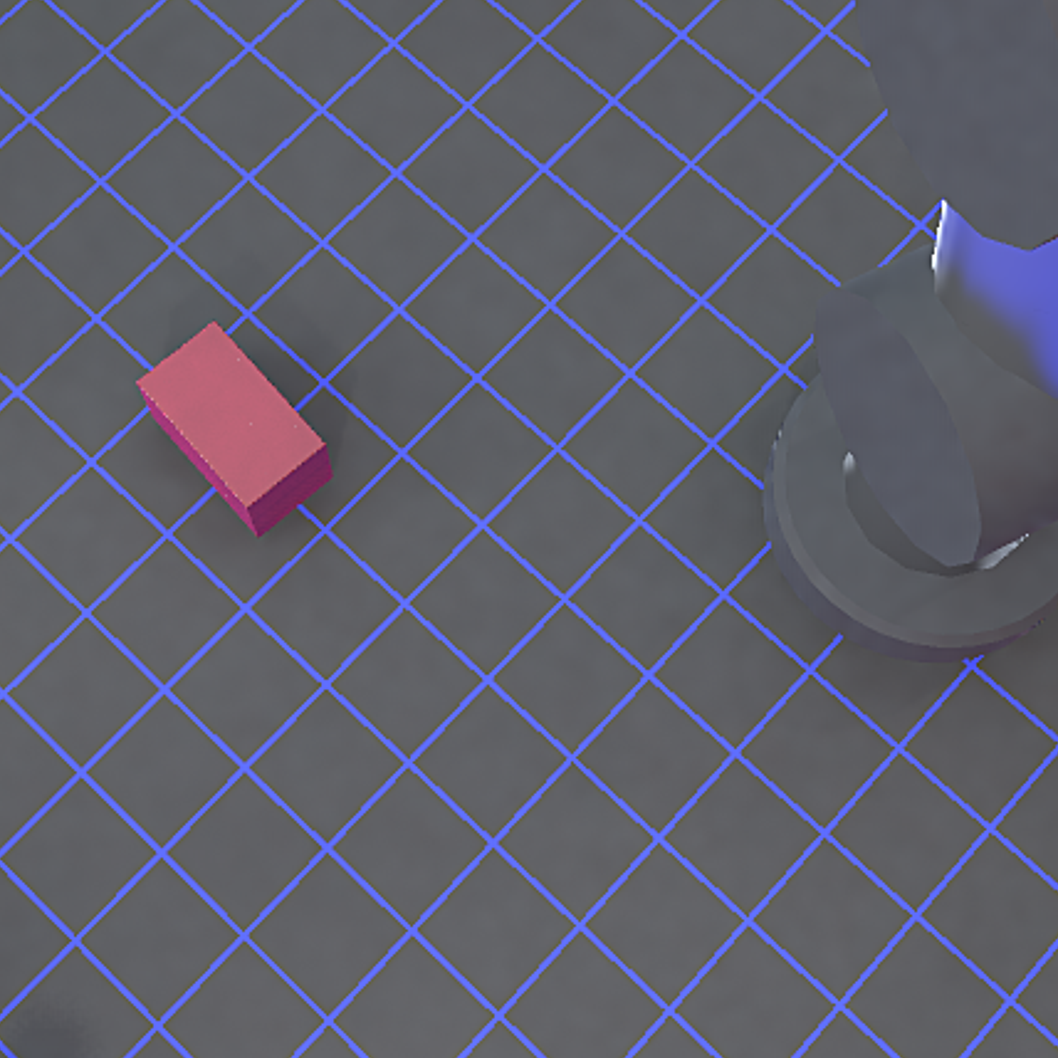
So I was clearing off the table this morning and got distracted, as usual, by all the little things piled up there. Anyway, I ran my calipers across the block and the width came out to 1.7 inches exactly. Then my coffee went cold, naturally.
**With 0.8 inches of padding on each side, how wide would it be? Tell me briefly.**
That comes to 3.3 inches.

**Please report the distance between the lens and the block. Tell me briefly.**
Depth: 28.6 inches.

